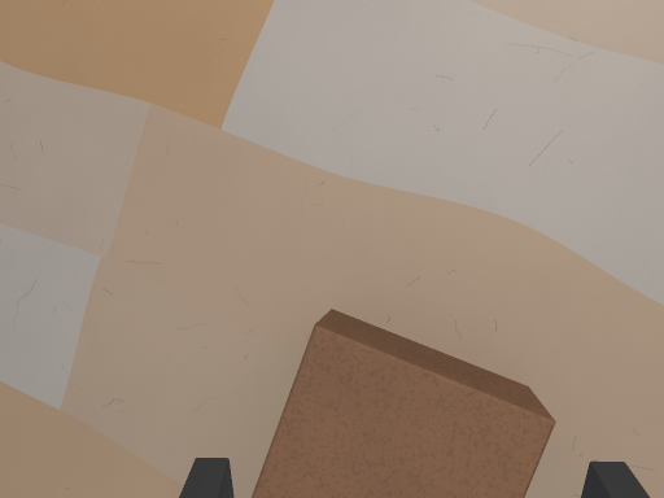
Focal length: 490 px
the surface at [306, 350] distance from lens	123 mm
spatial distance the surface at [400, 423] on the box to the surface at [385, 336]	26 mm
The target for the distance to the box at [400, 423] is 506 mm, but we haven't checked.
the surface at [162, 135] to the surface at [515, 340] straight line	126 mm
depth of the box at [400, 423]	119 mm
